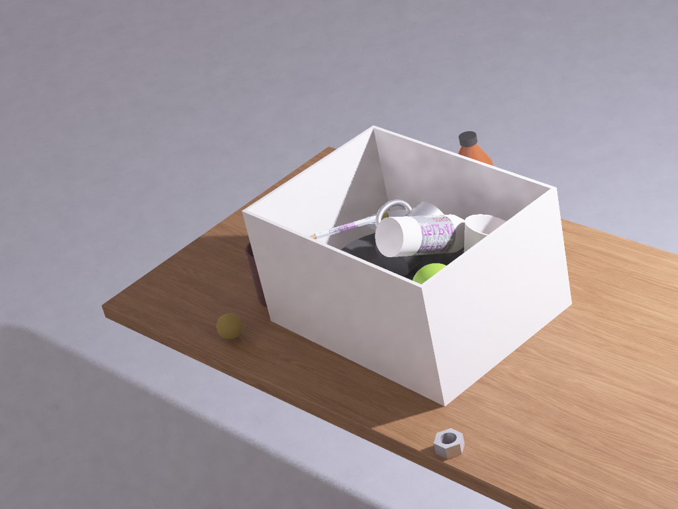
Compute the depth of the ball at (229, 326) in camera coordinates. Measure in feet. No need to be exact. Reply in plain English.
The depth is 8 ft.
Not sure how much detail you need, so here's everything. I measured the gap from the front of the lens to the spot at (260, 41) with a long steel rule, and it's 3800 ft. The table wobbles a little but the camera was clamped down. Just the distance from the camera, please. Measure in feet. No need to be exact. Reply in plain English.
Roughly 16 ft. The 3800 ft figure must have the wrong number or unit.
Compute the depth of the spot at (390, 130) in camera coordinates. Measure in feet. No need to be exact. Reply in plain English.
Its depth is about 14 ft.
